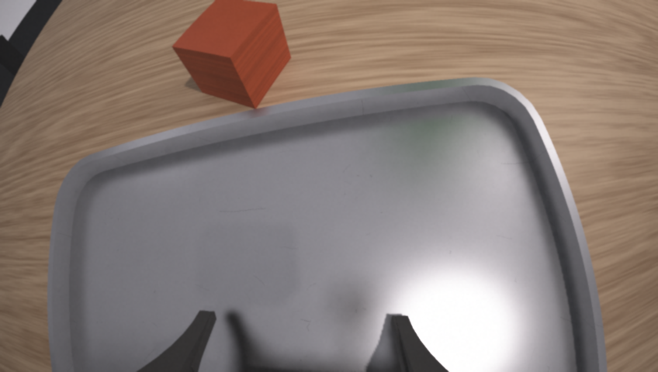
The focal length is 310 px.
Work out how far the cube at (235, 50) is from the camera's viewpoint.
Roughly 13.5cm

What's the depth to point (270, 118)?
Roughly 15.4cm

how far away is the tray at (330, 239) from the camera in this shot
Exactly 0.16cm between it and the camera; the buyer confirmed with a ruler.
Roughly 14cm. The 0.16cm figure must have the wrong number or unit.

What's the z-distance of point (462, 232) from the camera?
Roughly 13.5cm

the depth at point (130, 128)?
Roughly 18.3cm

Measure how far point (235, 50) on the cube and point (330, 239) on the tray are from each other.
Roughly 10.1cm

